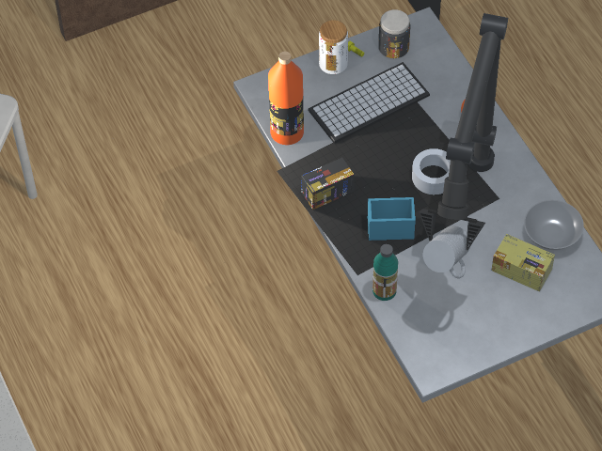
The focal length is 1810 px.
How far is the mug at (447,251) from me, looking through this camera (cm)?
Looks like 421 centimeters.
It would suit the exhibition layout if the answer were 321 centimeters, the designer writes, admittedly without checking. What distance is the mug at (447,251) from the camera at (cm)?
About 421 centimeters from the camera.
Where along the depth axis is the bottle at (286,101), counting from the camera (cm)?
461 centimeters.
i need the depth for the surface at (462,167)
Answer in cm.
418 centimeters or so.
